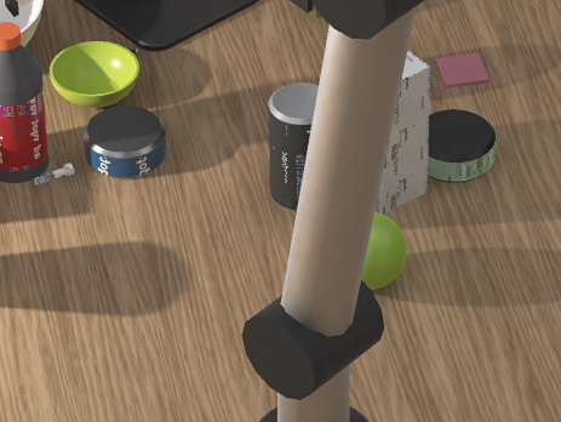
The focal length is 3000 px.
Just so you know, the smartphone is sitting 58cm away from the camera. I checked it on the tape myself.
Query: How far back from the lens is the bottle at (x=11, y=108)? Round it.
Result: 303cm
